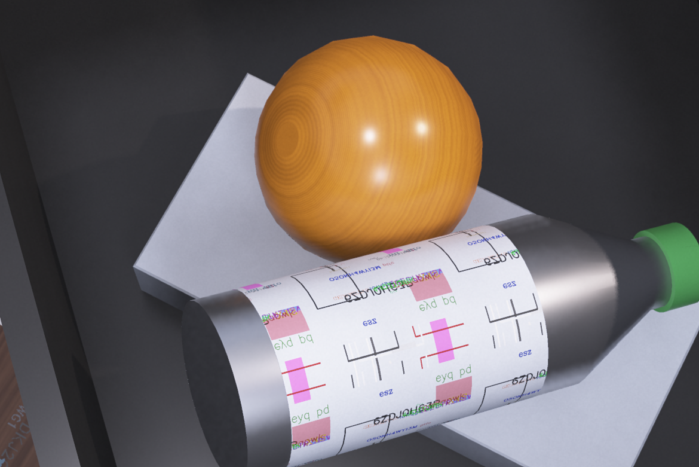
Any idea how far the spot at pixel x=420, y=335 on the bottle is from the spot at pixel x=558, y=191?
15.6 centimeters
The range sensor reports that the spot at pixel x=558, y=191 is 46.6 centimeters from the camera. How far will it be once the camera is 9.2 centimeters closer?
37.4 centimeters
